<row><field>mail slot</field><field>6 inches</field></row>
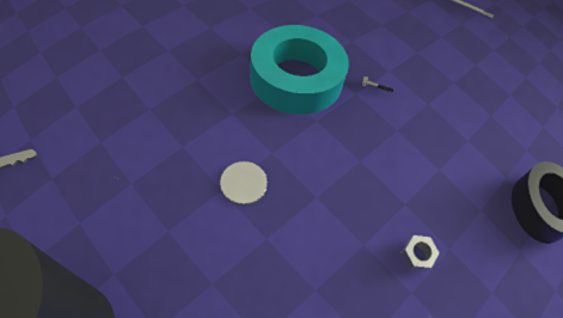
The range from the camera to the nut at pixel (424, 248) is 8 inches.
